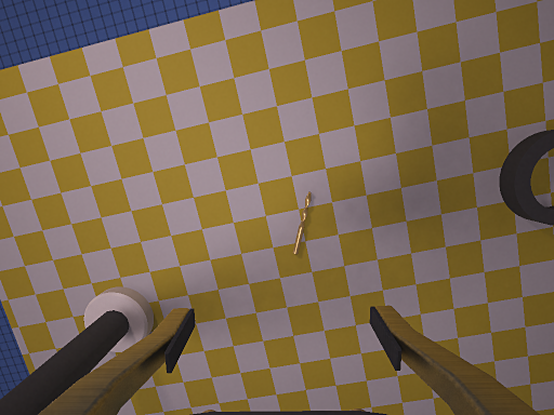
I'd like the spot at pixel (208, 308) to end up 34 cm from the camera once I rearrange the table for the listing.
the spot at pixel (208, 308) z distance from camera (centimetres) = 39
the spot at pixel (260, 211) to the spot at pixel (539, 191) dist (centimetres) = 35
